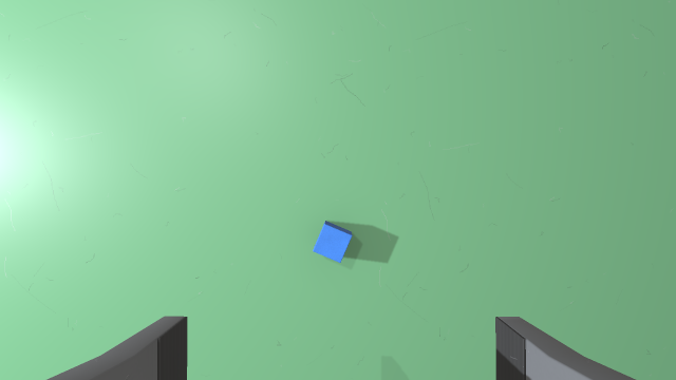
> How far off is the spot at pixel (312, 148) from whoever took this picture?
34.9cm
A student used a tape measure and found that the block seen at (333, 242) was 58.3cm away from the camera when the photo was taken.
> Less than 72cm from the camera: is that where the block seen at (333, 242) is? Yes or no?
yes
